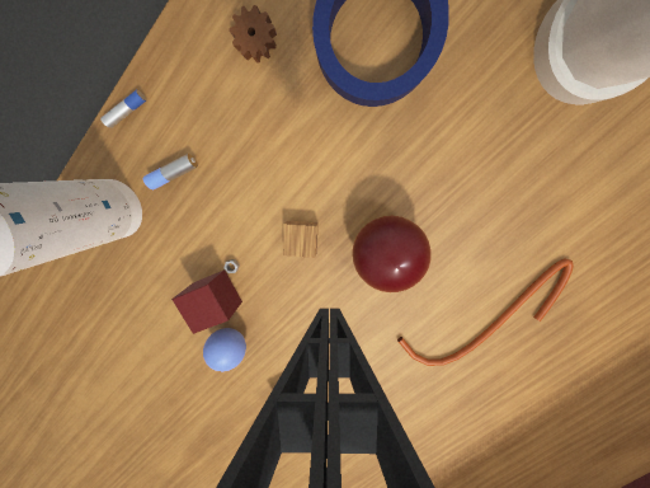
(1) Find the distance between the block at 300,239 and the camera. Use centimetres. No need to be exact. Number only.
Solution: 26
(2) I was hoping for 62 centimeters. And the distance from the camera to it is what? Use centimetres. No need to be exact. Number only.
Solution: 26
